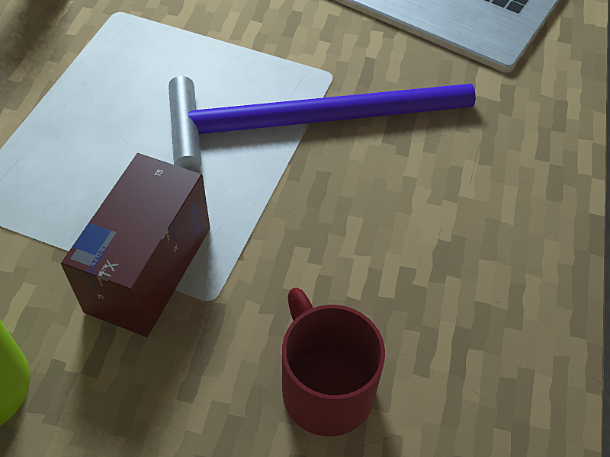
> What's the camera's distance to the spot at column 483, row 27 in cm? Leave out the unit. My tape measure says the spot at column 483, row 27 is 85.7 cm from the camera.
85.7
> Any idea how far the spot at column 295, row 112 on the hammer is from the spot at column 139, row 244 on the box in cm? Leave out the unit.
24.5
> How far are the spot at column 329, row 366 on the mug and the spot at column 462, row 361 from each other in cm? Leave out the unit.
11.3
